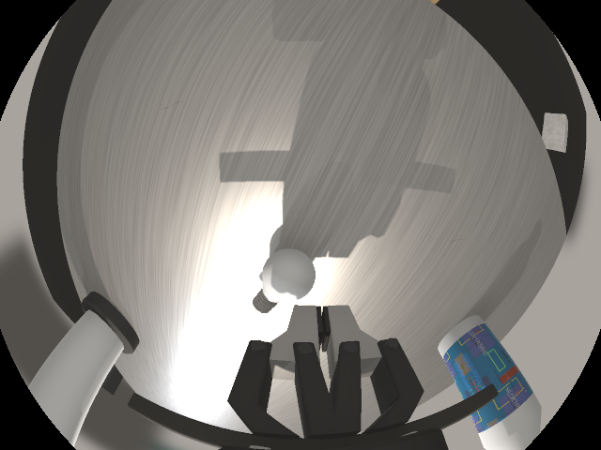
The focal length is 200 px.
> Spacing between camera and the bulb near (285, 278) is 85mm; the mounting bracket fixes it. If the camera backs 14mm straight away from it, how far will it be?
99mm
